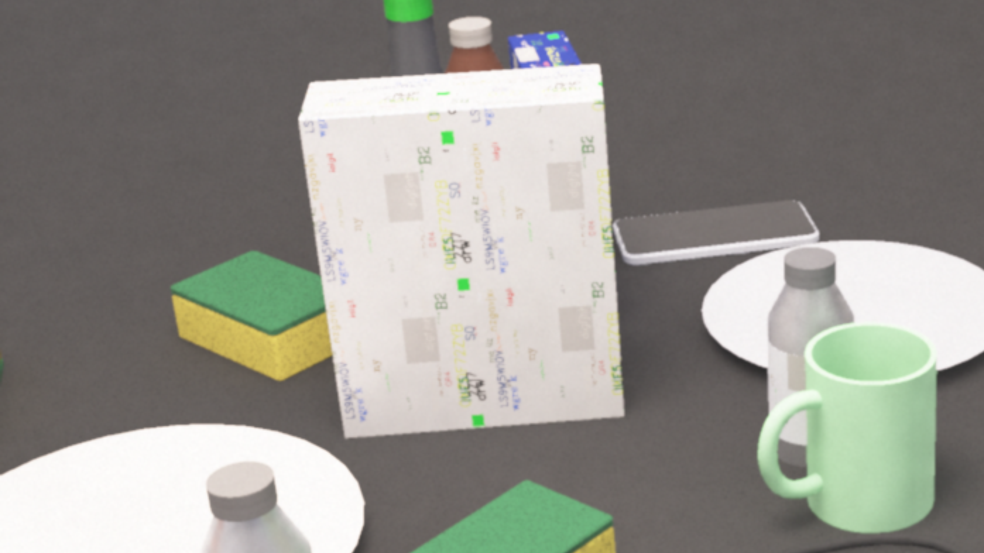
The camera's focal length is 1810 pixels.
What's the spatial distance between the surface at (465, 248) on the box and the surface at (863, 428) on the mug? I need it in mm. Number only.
260
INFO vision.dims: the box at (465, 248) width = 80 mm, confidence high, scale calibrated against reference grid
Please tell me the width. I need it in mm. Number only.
80
